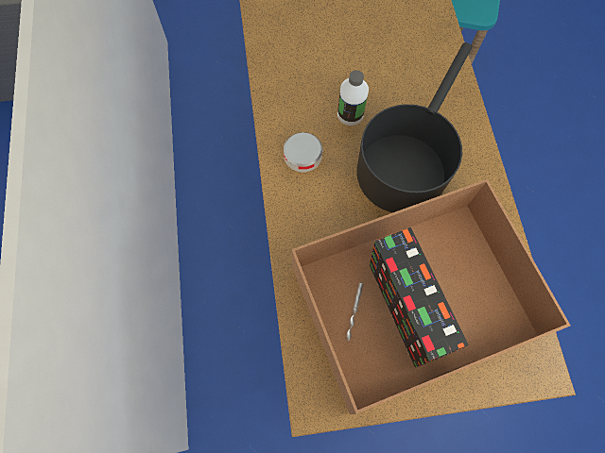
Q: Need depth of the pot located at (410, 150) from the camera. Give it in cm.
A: 111.8
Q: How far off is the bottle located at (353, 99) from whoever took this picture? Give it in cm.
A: 105.5
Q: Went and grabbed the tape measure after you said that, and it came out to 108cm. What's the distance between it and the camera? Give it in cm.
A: 108
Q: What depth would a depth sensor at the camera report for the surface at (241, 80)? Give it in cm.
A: 199.7
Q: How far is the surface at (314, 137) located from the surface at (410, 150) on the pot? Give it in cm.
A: 22.3
